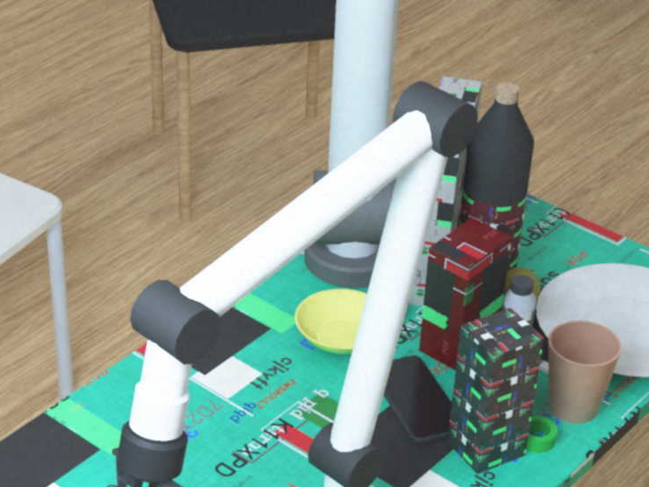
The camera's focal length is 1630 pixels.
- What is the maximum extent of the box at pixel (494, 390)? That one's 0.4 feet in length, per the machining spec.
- 0.4 feet.
